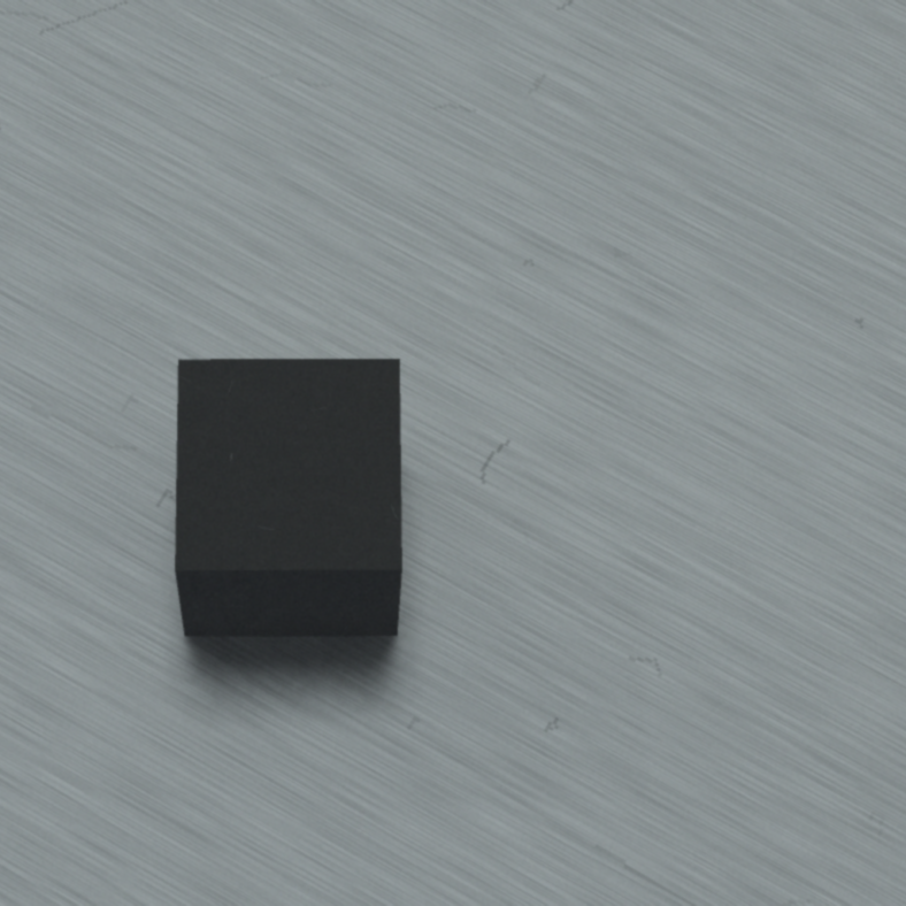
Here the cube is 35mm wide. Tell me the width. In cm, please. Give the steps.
Physical size ~ 3.5 cm (from the question)
Answer: 3.5 cm
